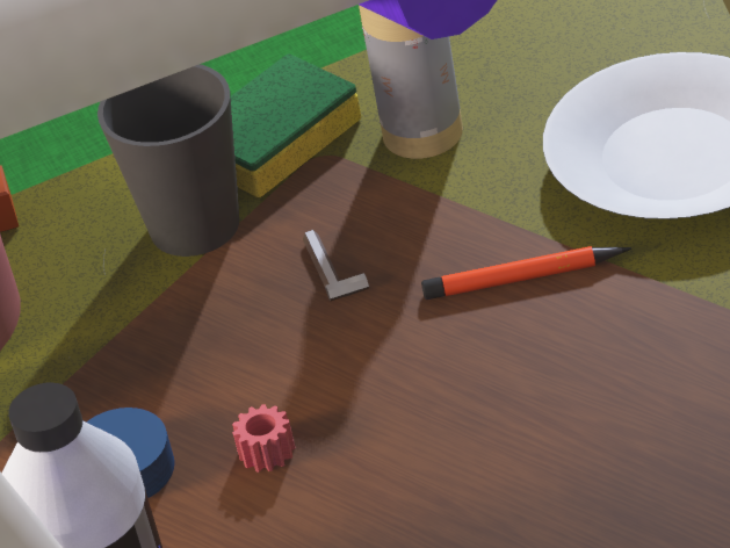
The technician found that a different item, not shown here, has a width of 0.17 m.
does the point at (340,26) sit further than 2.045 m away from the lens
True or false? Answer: True.
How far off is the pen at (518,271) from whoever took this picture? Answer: 1.347 m.
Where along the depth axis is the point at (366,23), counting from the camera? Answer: 1.396 m.
